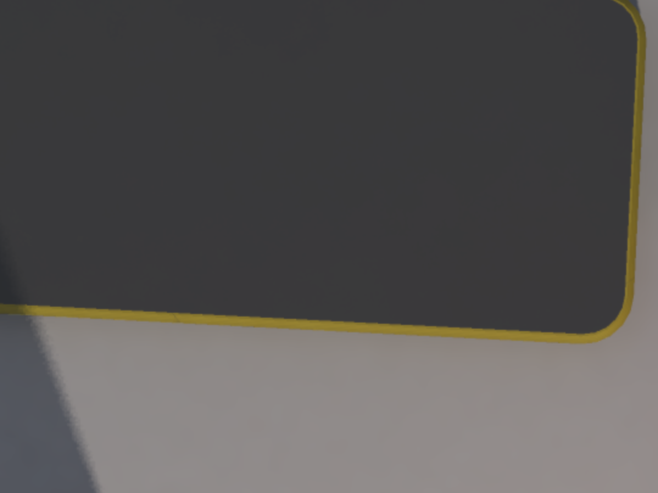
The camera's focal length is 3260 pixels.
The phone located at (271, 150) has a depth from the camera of 28 inches.
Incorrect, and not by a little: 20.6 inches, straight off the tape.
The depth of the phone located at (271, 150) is 20.6 inches.
